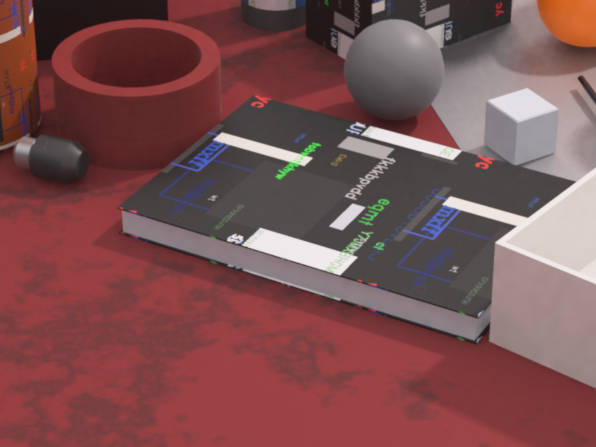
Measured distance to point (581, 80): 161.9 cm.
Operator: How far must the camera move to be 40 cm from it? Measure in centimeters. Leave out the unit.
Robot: 121.9
